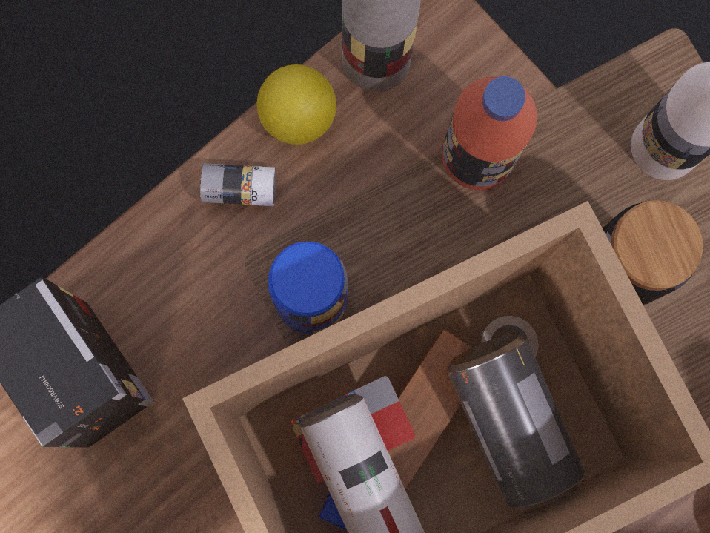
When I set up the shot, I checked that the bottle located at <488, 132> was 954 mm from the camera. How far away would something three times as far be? 2862 mm
